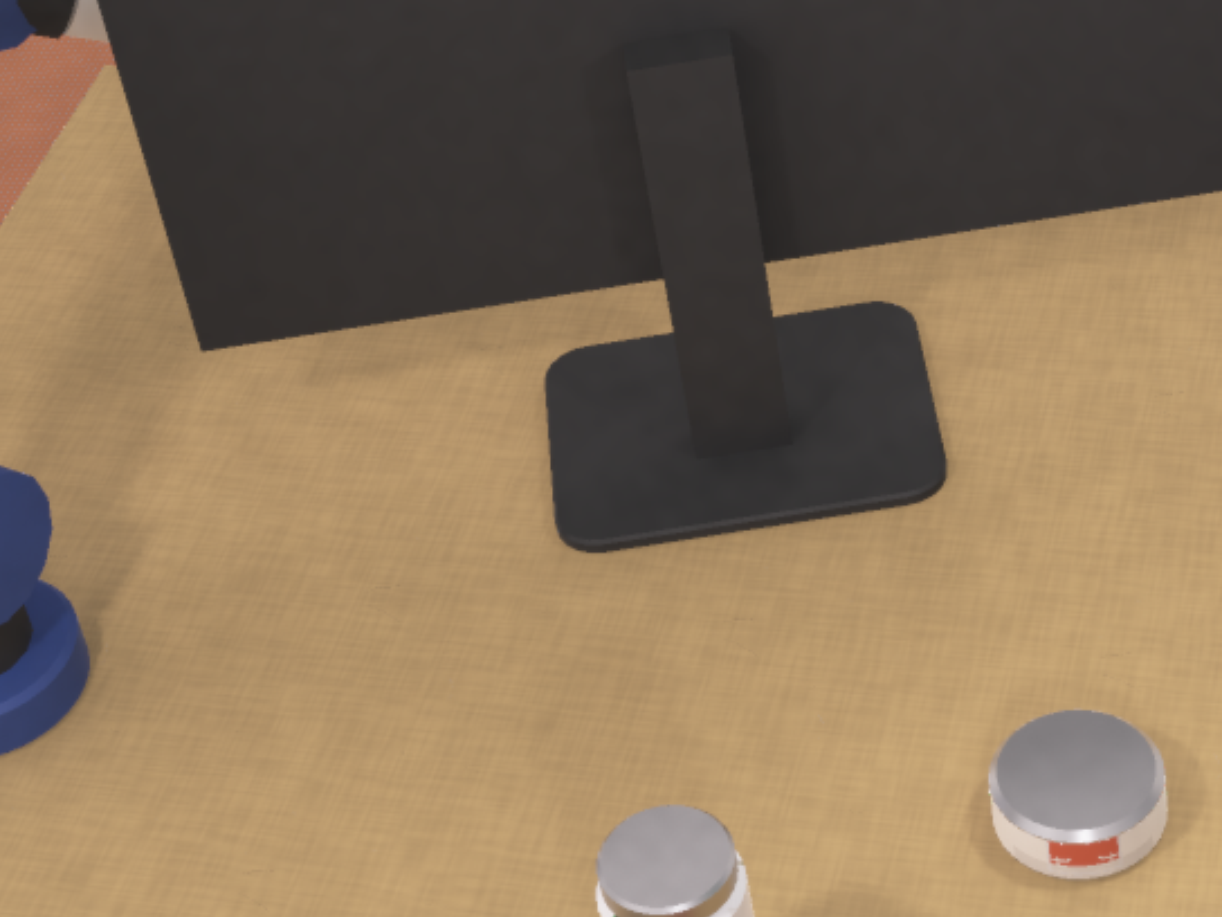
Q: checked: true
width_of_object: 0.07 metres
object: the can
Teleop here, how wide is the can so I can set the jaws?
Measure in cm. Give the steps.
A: True span ~ 7.0 cm (as stated)
So the width is 7.0 cm.
